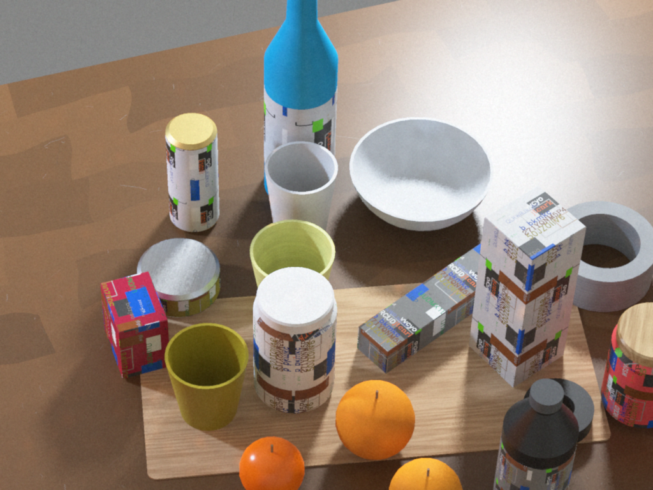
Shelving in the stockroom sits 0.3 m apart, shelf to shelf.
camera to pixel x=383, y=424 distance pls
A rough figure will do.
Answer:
Roughly 1.9 m
